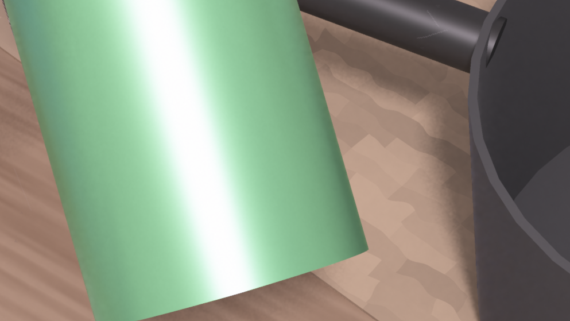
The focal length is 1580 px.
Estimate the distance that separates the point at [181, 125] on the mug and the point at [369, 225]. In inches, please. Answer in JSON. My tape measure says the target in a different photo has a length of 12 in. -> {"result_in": 10}
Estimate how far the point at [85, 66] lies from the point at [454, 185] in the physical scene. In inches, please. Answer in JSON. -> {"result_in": 11}
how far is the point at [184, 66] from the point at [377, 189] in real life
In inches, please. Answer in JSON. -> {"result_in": 11}
